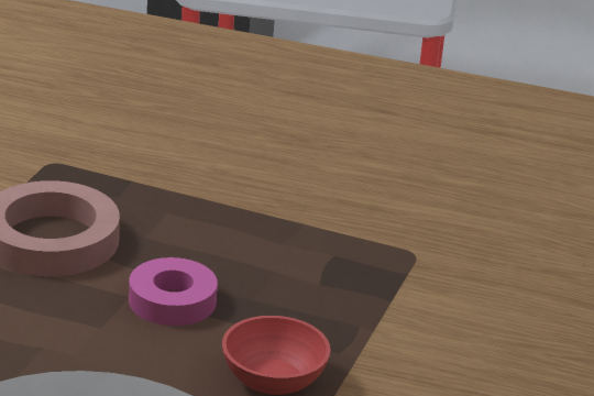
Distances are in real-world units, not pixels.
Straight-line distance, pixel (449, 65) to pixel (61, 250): 2.33 m.
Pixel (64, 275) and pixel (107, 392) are 0.18 m apart.
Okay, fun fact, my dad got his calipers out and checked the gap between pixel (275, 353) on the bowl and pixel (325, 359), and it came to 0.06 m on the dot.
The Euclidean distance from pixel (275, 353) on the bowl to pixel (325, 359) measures 0.06 m.
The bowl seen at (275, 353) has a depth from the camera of 1.41 m.
